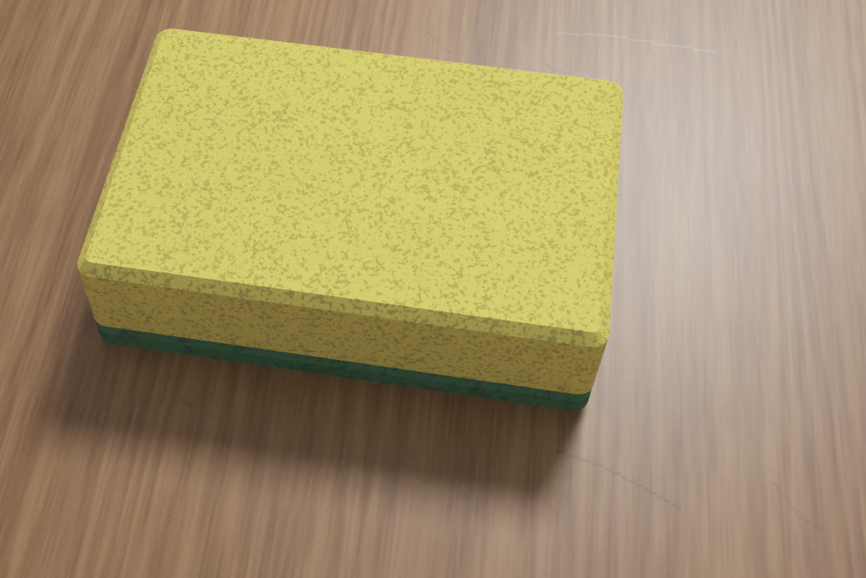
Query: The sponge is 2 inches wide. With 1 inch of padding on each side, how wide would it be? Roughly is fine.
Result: Going by the figure you gave, it's 4 inches.
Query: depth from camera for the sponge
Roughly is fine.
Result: It's 7 inches away.
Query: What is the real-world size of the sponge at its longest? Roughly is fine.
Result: 3 inches.
